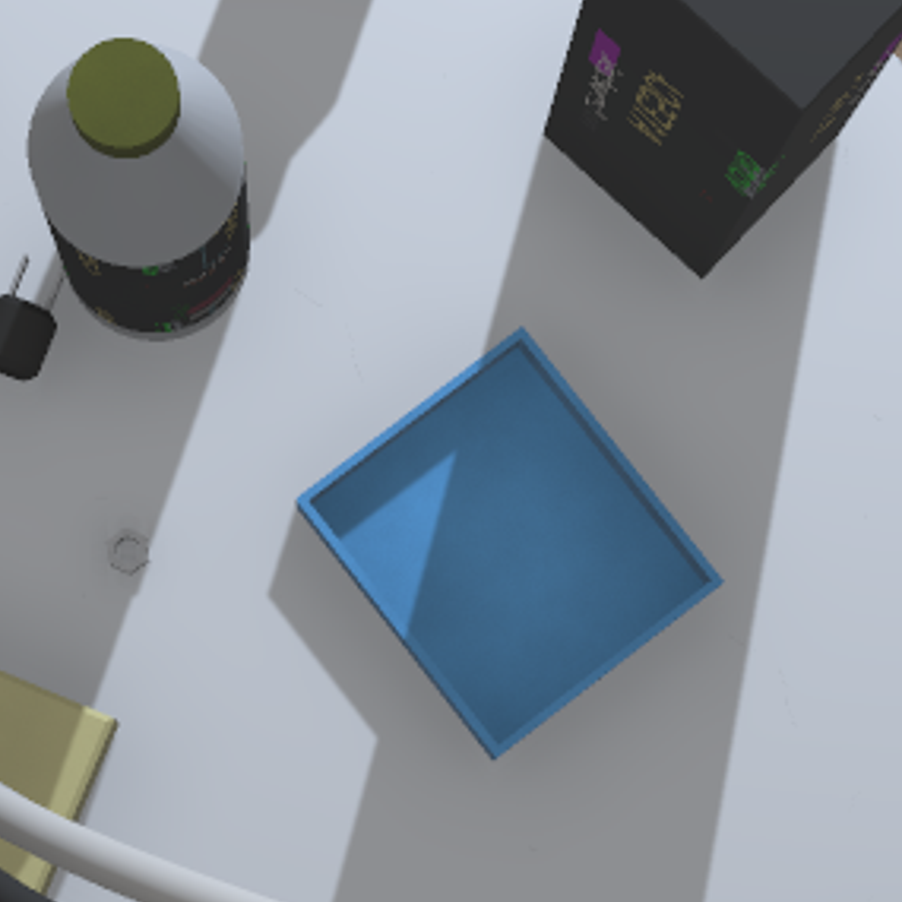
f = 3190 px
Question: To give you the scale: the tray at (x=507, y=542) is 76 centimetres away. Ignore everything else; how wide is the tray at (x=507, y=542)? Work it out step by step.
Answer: Distance from the camera = 76.0 cm (from the question)
Opposite edges: (394, 629), (622, 453)
Span in pixels = √((622 - 394)² + (629 - 453)²) = 288 px
Physical span = distance from the camera · span in pixels / focal length = 76.0 · 288 / 3190 = 6.9 cm
